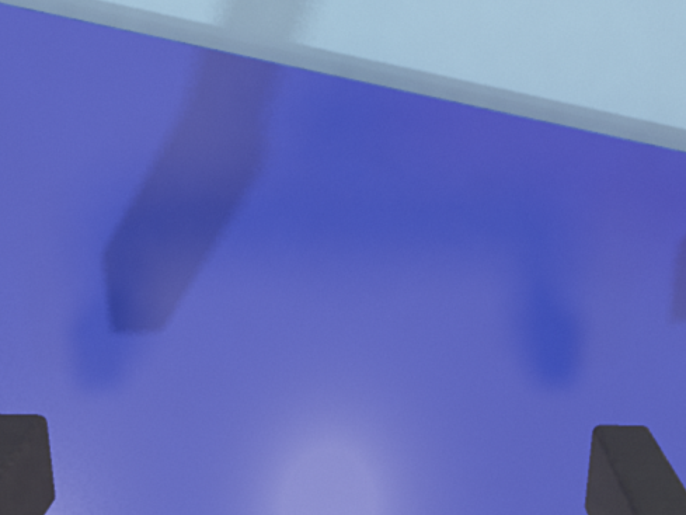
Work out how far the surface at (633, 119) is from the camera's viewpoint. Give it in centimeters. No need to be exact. 14 centimetres
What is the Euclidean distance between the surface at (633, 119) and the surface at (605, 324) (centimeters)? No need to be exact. 4 centimetres
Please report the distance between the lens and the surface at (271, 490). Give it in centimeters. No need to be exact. 17 centimetres
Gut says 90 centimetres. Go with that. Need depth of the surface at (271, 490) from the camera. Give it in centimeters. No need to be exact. 17 centimetres
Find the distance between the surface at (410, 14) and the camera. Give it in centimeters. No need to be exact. 14 centimetres
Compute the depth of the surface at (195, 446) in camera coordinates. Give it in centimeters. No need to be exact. 16 centimetres
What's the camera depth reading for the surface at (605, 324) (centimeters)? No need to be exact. 15 centimetres
